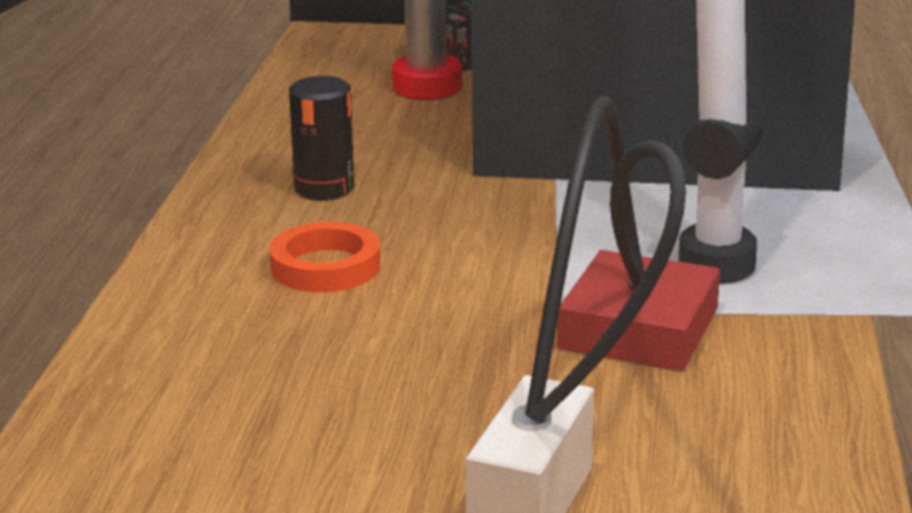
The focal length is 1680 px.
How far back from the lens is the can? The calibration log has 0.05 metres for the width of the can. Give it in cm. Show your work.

True span ≈ 5.0 cm (from the question)
Edges: (291, 139), (351, 136)
Span in pixels = √((351 - 291)² + (139 - 136)²) = 60 px
Depth = focal length · true span / span in pixels = 1680 · 5.0 / 60 = 140.0 cm
